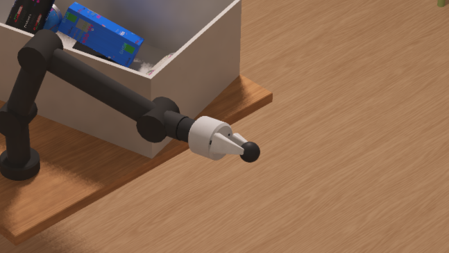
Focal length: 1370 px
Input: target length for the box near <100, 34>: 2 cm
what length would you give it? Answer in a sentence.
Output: Along its longest axis, the box near <100, 34> measures 20 cm.
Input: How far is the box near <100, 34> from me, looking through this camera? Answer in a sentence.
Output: The camera depth at the box near <100, 34> is 338 cm.
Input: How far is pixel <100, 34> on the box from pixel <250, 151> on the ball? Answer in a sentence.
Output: The segment joining pixel <100, 34> on the box and pixel <250, 151> on the ball has a length of 74 cm.
